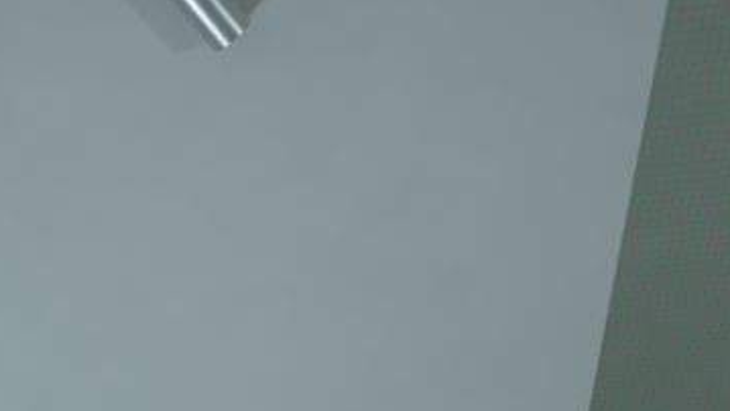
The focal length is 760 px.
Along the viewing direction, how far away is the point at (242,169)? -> 37.5 cm
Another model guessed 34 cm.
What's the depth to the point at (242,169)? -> 37.5 cm
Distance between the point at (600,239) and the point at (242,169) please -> 19.8 cm
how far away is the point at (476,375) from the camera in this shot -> 46.5 cm
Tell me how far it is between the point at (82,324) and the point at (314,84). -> 18.4 cm
